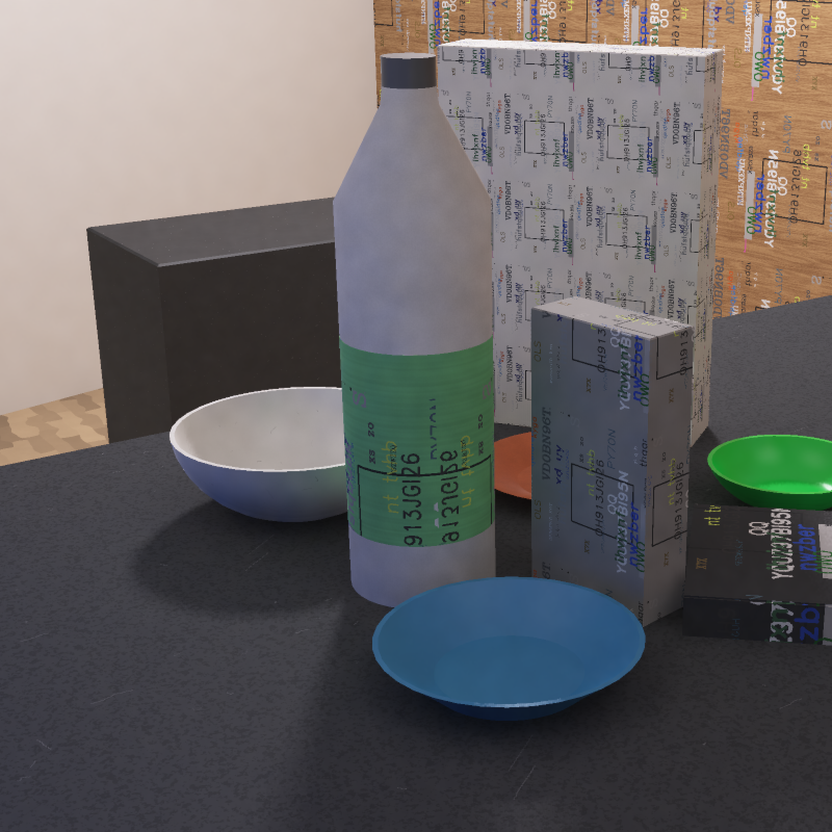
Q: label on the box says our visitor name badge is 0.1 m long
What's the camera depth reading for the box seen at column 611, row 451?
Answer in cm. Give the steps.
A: Physical size: about 16.8 cm
Endpoints: (612, 306), (612, 598)
Size in pixels = 598 - 306 = 292 px
Focal length: about 1470 px
Distance = focal length * physical size / size in pixels = 1470 * 16.8 / 292 = 84.6 cm
